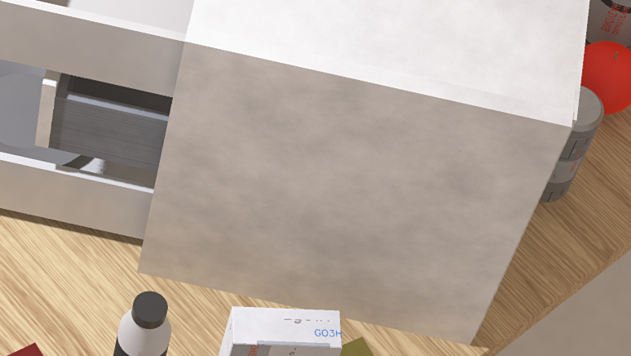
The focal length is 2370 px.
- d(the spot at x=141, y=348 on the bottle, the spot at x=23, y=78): 35 cm
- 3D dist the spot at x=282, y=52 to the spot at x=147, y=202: 30 cm
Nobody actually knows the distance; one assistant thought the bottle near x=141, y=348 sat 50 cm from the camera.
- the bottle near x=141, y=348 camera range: 203 cm
